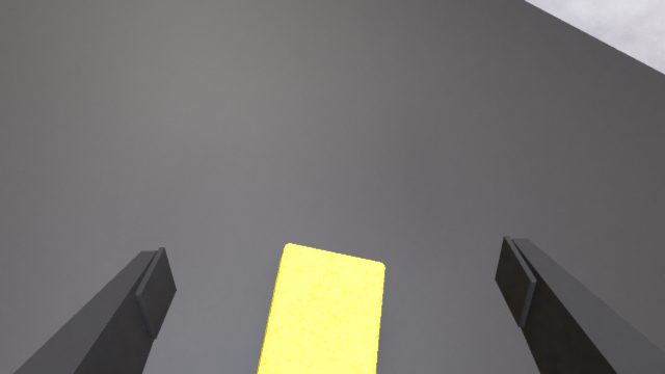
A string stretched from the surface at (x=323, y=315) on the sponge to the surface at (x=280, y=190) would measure 3.7 inches.
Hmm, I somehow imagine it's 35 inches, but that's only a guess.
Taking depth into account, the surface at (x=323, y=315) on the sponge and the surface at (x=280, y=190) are 3.7 inches apart.
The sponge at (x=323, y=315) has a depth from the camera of 8.5 inches.
